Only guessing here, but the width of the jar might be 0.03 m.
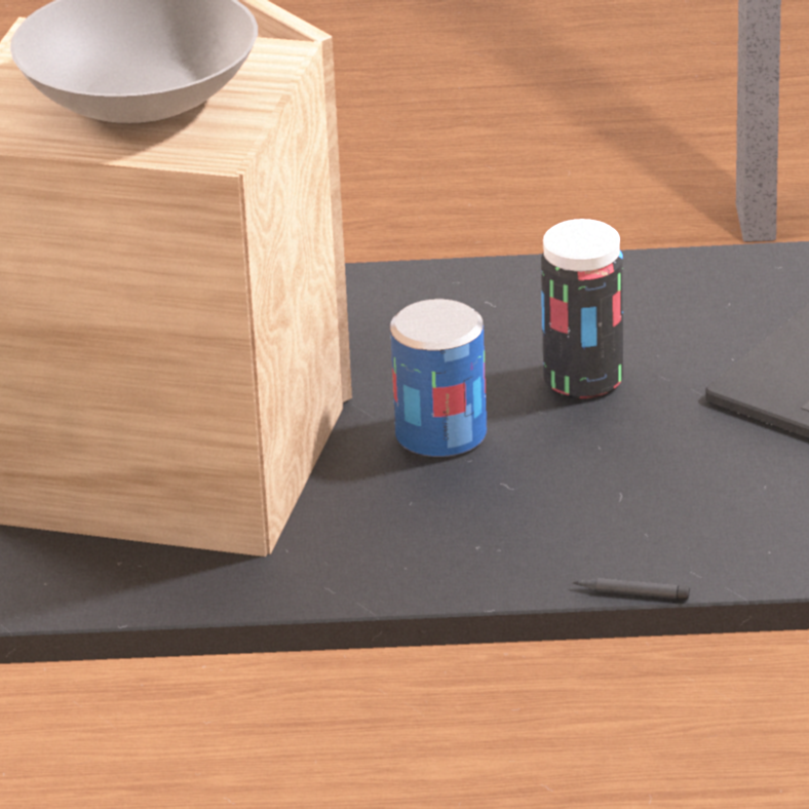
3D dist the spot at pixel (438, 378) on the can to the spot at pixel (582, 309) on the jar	0.14 m
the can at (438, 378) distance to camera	2.86 m
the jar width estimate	0.06 m
